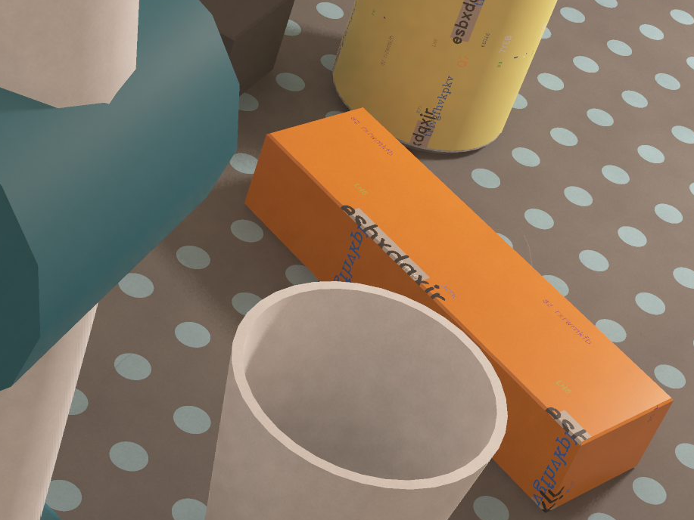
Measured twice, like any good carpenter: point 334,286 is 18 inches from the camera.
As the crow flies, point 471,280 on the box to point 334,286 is 4 inches.
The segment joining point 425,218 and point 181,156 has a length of 10 inches.
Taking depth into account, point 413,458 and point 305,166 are 5 inches apart.
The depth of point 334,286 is 18 inches.
